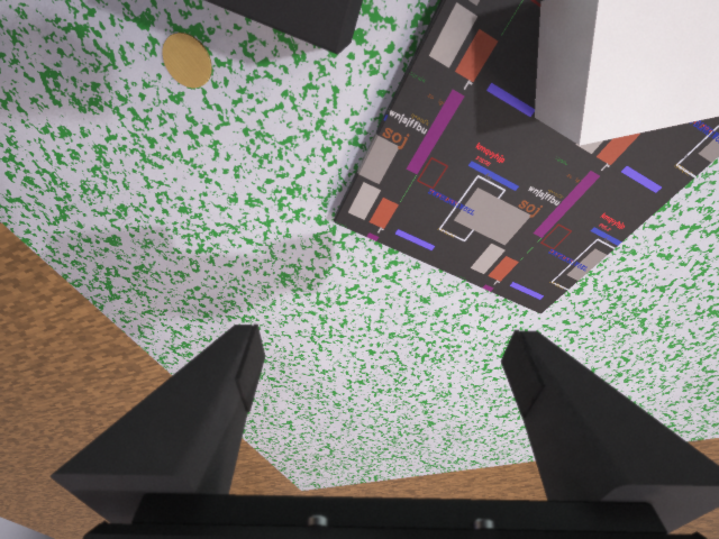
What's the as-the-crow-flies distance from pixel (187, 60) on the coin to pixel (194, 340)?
223 millimeters
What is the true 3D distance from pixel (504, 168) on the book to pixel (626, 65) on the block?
75 millimeters
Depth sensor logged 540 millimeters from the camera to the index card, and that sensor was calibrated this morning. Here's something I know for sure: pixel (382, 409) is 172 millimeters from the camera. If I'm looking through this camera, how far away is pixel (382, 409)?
172 millimeters
